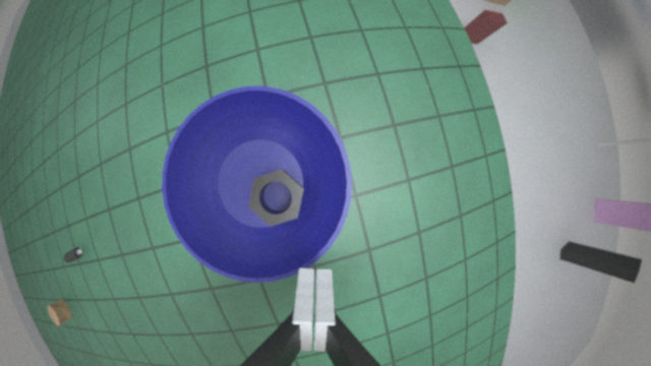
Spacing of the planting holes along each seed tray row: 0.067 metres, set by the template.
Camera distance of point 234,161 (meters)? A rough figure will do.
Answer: 0.16
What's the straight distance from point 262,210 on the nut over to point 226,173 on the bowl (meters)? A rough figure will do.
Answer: 0.04
